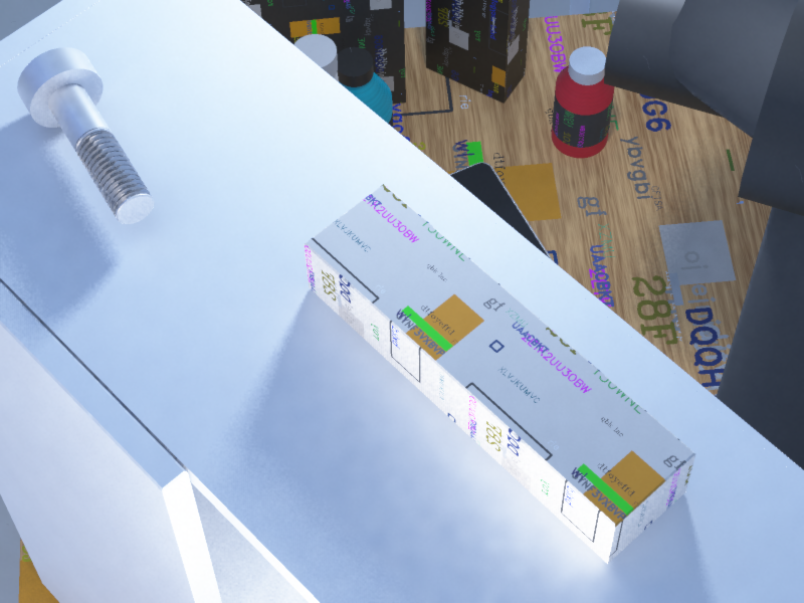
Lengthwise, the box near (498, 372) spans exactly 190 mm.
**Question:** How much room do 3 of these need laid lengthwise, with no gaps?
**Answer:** 570 mm

